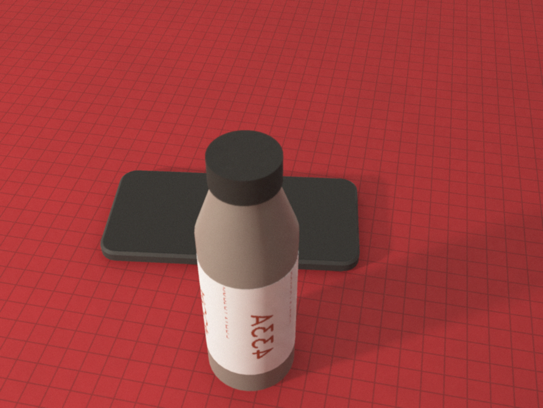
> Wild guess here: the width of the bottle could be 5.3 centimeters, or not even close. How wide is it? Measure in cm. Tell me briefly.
For the bottle, the width is 4.2 centimeters.
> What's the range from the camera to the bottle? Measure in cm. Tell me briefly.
Seen from the camera, the bottle lies at a depth of 27.7 centimeters.
